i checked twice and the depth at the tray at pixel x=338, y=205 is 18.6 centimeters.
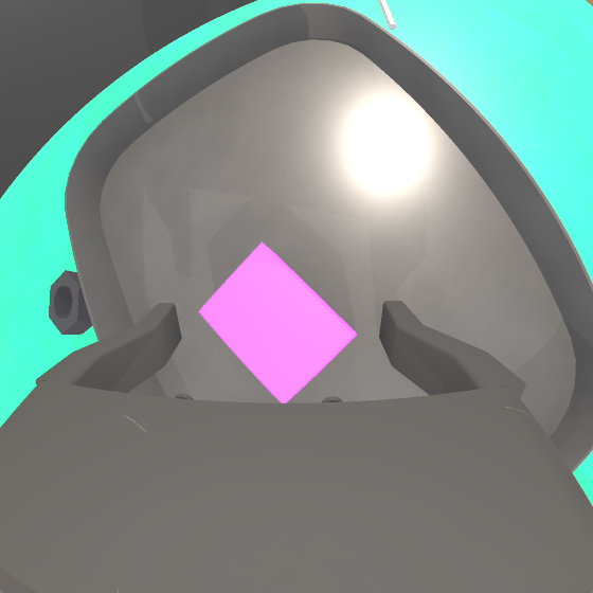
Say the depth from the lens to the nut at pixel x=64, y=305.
21.7 centimeters
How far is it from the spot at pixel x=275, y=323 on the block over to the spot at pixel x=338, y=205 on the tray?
8.6 centimeters
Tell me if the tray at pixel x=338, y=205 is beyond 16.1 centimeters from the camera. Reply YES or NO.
YES
